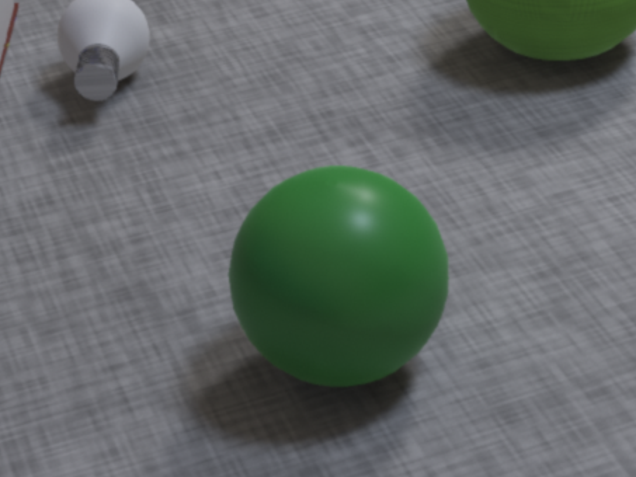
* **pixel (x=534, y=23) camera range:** 58.1 cm.
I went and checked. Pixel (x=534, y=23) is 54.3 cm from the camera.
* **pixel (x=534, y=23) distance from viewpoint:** 54.3 cm.
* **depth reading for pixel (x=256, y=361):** 45.6 cm.
